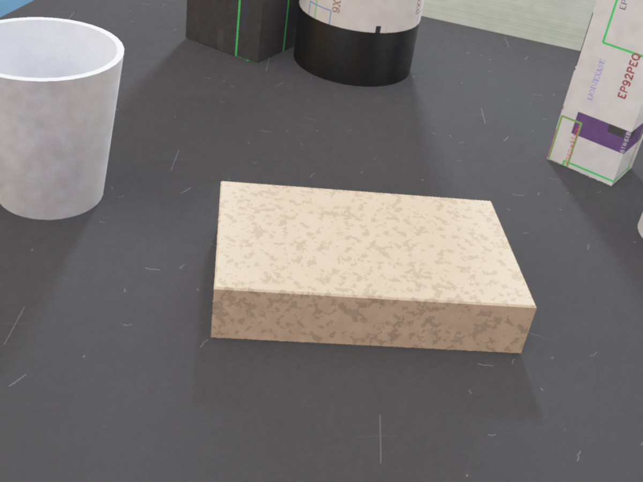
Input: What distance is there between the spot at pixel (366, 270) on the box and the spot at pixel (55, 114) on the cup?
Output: about 155 millimeters
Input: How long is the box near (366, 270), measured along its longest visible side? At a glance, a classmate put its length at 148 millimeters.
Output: about 136 millimeters
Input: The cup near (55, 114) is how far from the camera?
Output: about 375 millimeters
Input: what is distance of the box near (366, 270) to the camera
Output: about 366 millimeters
